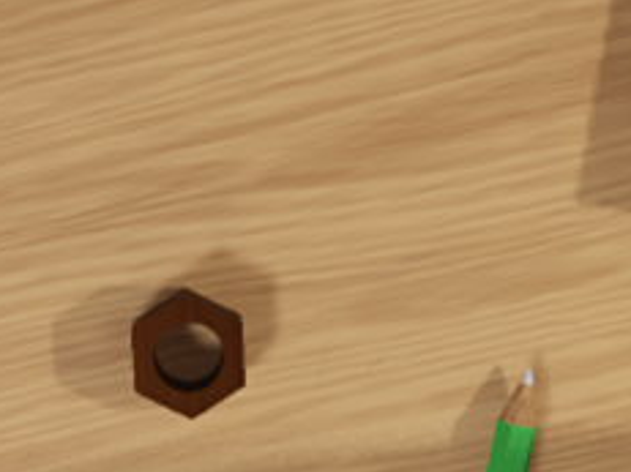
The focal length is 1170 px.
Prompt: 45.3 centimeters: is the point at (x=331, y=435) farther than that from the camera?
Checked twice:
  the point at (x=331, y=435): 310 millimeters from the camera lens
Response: No.

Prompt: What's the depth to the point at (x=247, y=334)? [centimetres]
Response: 30.5 centimeters.

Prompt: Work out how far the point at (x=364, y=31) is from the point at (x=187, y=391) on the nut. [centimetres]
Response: 10.2 centimeters.

